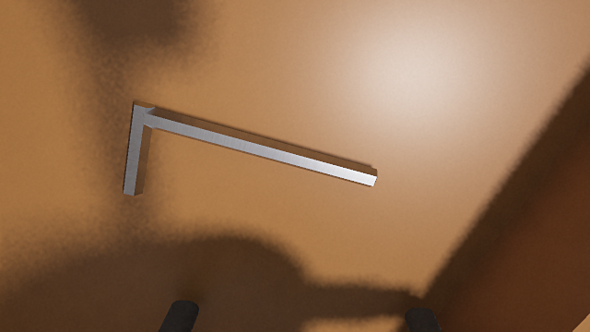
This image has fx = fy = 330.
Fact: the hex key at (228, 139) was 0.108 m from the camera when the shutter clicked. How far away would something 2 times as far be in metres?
0.216

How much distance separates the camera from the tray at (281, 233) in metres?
0.128

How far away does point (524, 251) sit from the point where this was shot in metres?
0.116

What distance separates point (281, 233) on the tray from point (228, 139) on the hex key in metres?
0.043

